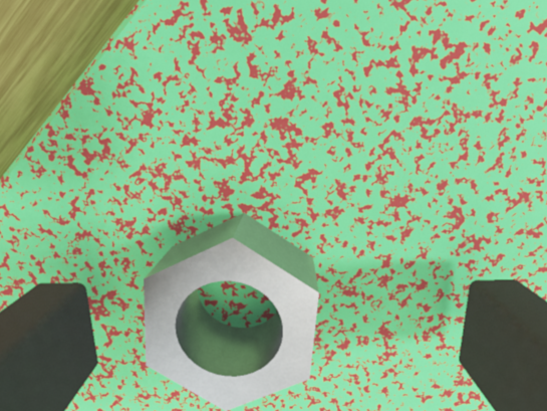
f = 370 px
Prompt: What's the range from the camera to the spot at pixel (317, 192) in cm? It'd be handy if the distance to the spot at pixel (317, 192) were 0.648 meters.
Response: 9.5 centimetres

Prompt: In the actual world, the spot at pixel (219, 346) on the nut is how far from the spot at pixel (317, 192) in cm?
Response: 4.8 centimetres

